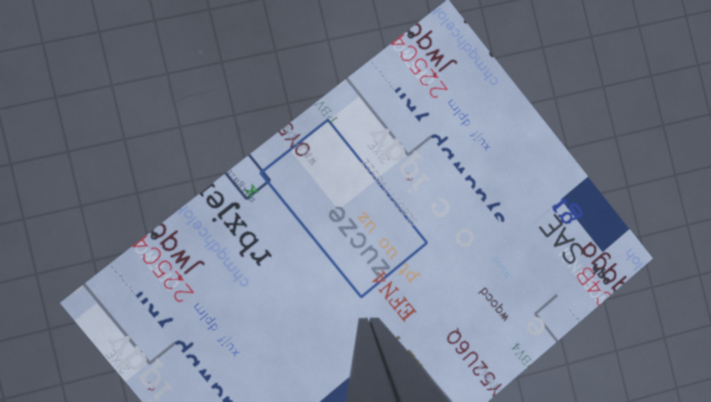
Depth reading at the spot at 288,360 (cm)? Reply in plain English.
The depth is 23.4 centimetres.
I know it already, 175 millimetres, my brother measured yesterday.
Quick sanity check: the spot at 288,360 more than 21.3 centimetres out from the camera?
no
